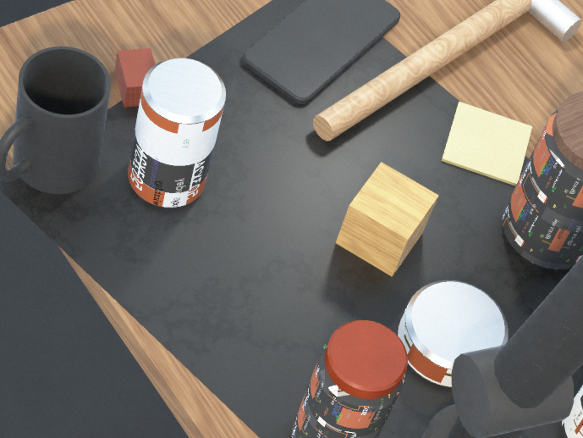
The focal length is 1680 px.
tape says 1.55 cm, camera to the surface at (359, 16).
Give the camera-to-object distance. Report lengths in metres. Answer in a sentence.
That 1.55 cm doesn't fit this picture. I'd estimate 1.55 meters.
